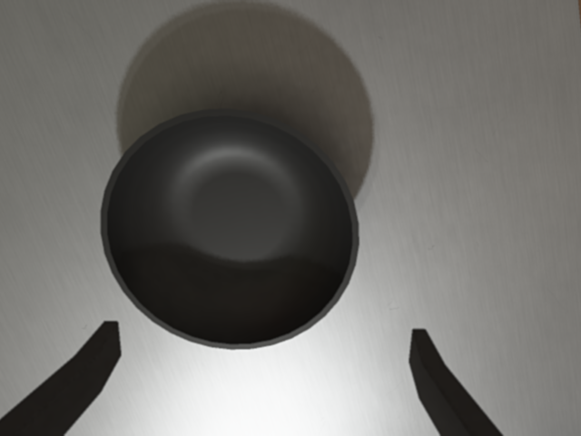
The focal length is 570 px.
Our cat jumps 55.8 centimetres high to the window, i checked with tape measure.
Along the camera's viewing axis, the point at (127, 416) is 33.6 centimetres out.
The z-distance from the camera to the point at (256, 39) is 25.9 centimetres.
